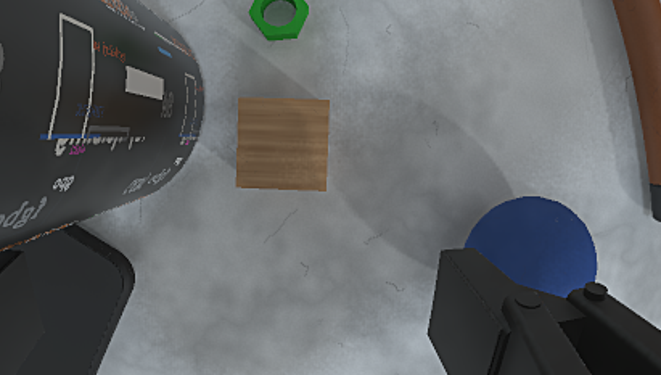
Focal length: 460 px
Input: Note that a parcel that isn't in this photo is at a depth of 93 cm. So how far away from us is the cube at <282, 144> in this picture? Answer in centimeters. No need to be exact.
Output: 12 cm
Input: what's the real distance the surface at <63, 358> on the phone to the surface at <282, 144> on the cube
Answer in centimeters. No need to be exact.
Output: 12 cm
